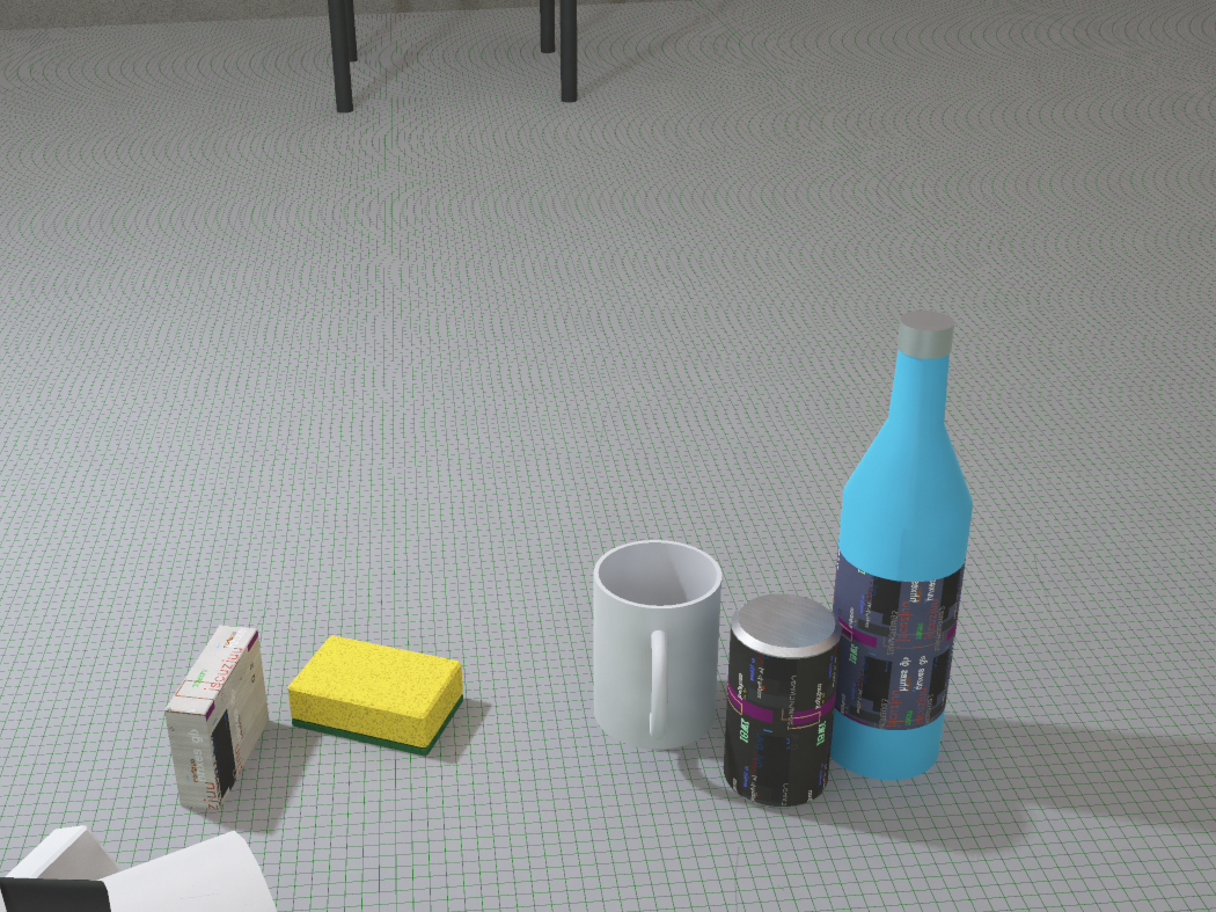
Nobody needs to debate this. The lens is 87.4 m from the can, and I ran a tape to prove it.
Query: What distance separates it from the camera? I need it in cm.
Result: 87.4 m can't be right. It looks like about 87.4 cm.
